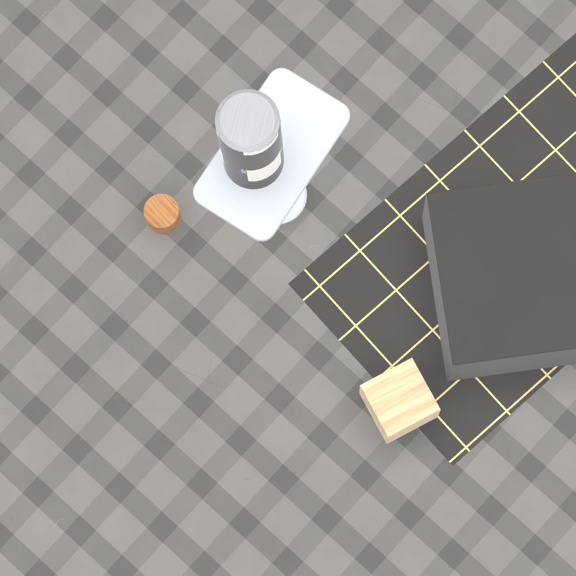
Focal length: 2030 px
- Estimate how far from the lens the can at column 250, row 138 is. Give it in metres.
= 1.64
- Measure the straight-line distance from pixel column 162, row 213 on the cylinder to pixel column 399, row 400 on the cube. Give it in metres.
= 0.29
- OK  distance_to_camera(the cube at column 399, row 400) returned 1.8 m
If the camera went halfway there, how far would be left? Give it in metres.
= 0.9
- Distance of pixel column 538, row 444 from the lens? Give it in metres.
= 1.84
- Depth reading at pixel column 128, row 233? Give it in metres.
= 1.89
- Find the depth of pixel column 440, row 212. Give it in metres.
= 1.79
